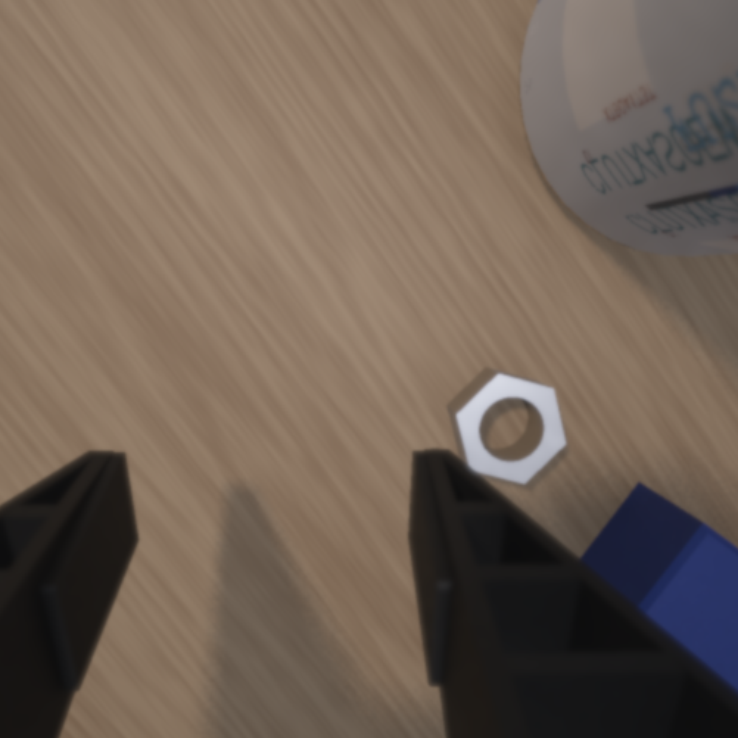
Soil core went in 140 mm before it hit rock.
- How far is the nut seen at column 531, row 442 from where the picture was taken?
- It's roughly 136 mm from the lens.
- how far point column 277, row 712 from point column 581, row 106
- Roughly 131 mm.
